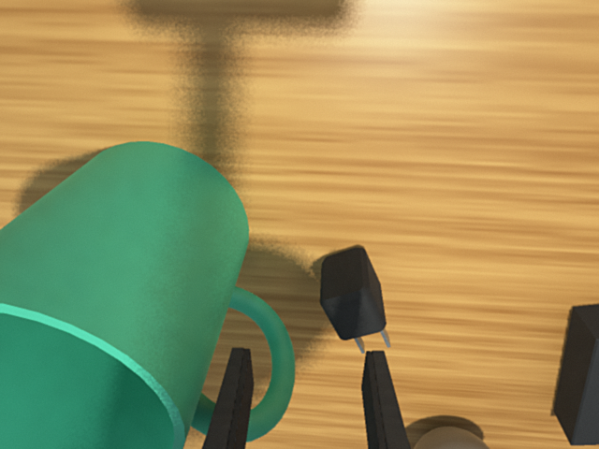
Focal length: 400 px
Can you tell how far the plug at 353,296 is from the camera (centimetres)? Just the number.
16.2
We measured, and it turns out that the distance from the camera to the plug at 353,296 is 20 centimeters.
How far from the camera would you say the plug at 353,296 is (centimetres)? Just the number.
20
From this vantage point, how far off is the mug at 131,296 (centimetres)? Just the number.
12.8
